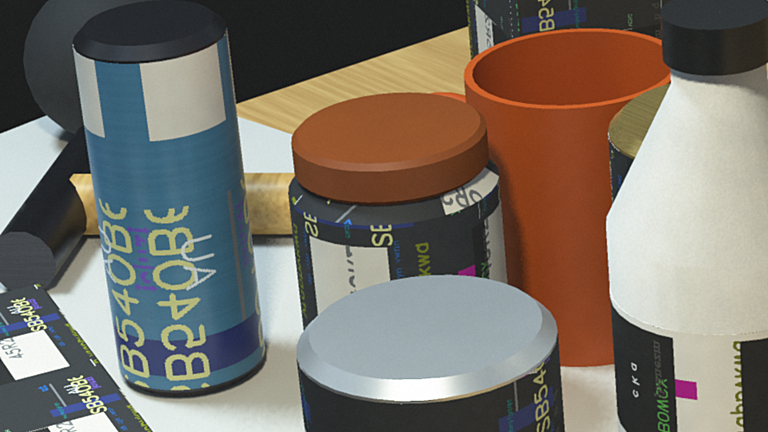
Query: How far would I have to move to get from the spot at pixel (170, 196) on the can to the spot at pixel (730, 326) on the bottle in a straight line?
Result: Roughly 27.9cm.
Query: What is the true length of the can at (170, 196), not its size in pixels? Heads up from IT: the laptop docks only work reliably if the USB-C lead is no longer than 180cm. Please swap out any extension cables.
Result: Roughly 14cm.
